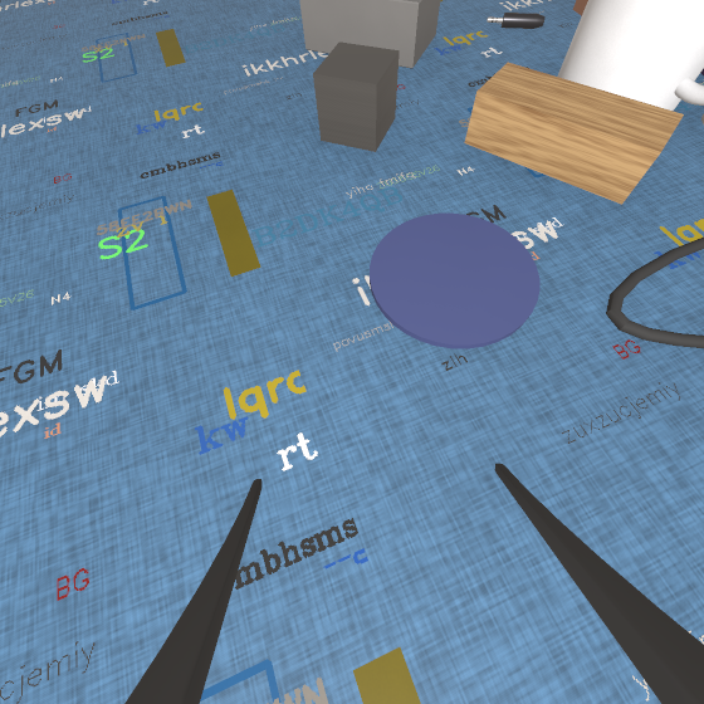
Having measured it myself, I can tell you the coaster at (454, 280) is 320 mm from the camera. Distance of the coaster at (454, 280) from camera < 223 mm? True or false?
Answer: false
